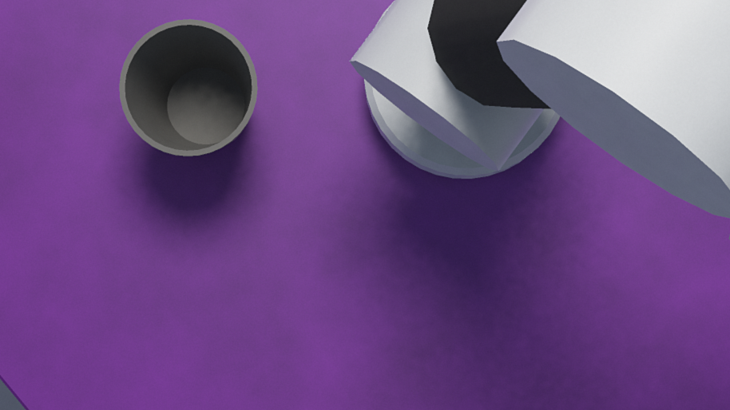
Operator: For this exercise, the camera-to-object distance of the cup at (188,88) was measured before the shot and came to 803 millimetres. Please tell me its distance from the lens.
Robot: 803 millimetres.
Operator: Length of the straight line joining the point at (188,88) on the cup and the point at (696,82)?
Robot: 472 millimetres.
